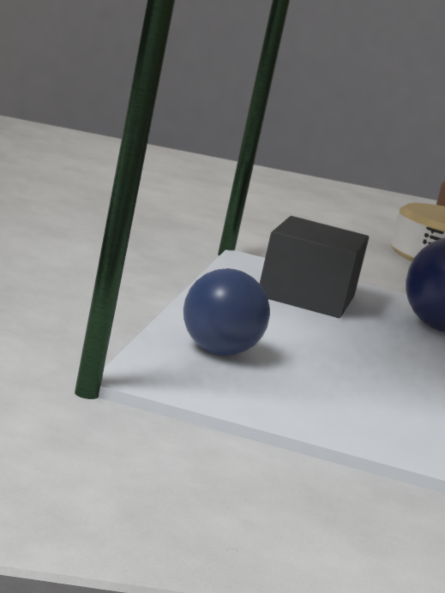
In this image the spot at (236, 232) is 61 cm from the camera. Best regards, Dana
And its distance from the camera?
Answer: The camera is 61 cm from the spot at (236, 232).
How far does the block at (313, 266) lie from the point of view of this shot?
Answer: The camera is 53.4 cm from the block at (313, 266).
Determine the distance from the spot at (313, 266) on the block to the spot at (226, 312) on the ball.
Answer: Straight line: 10.3 cm.
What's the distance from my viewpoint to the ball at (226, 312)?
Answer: That's 43.9 cm.
